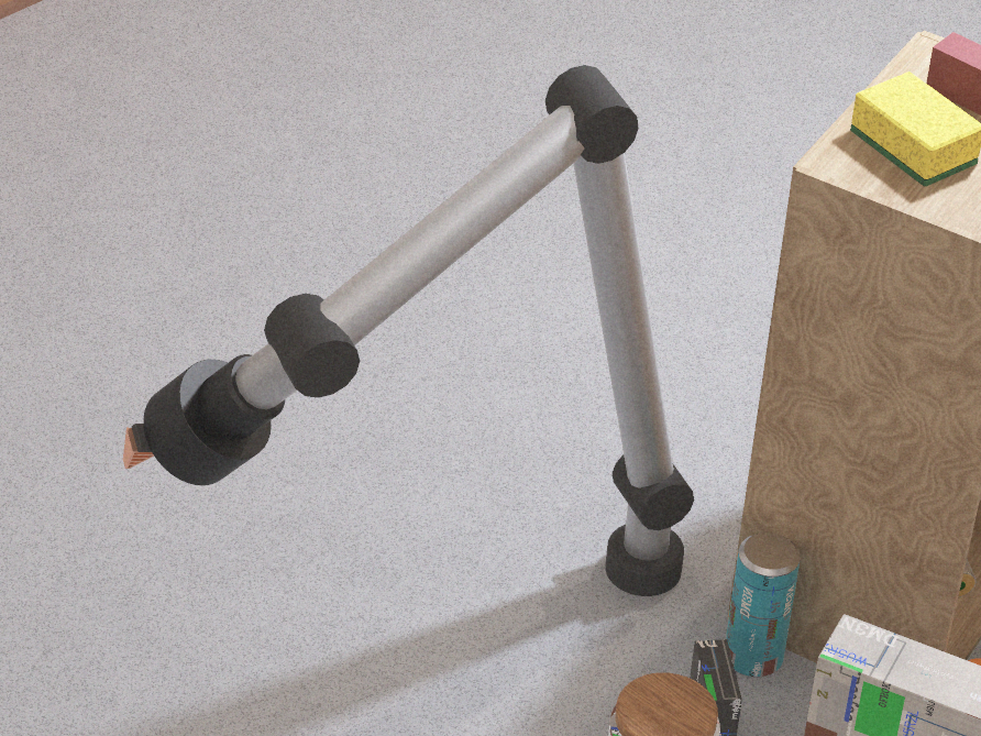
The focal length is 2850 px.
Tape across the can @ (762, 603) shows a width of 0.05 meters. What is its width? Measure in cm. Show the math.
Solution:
True size = 5.0 cm (from the question)
There's nothing to calculate: the width is 5.0 cm.
